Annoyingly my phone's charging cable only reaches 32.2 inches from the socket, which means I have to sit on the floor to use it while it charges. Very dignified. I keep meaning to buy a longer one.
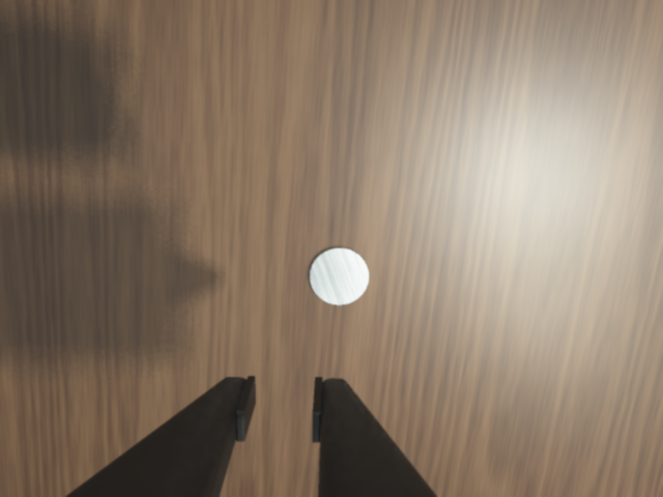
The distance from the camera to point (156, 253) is 7.7 inches.
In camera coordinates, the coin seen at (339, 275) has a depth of 7.7 inches.
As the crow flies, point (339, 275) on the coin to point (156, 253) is 3 inches.
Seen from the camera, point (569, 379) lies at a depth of 8.1 inches.
